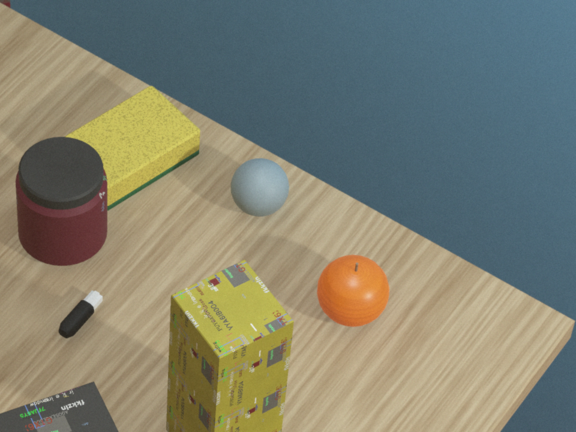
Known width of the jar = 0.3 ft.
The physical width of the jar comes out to 0.3 ft.
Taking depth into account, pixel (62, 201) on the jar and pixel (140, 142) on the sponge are 0.6 ft apart.
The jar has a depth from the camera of 7.1 ft.
